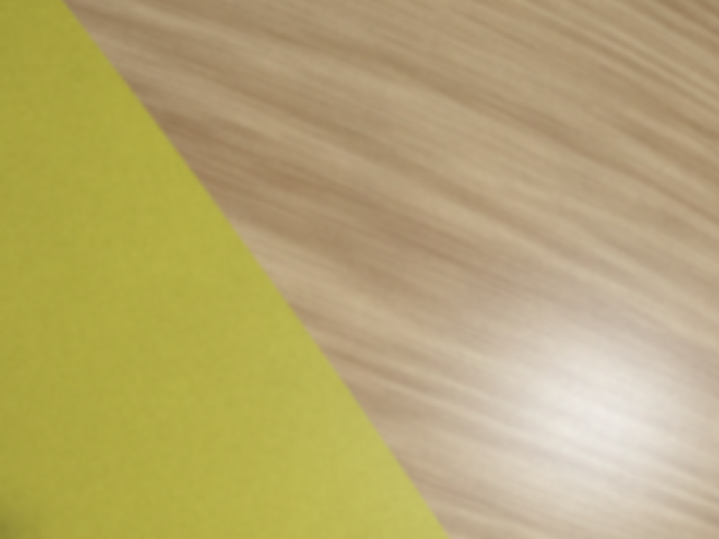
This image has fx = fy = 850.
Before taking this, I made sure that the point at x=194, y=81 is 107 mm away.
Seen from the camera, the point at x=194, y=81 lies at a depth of 107 mm.
